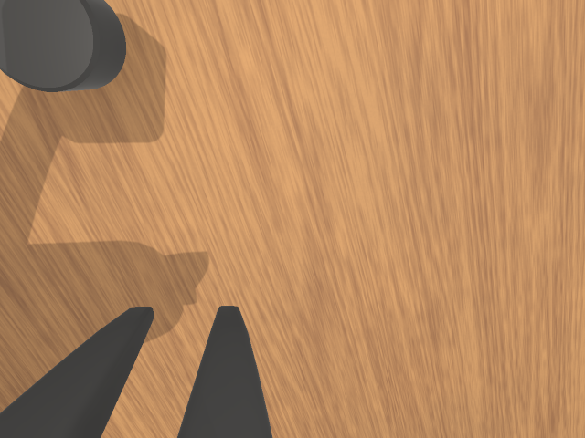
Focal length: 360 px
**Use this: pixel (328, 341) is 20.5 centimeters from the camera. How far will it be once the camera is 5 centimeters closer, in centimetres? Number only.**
15.5

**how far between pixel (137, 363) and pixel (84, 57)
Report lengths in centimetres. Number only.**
15.7

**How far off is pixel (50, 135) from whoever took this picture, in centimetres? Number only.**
14.9

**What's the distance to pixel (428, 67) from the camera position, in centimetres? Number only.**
15.5

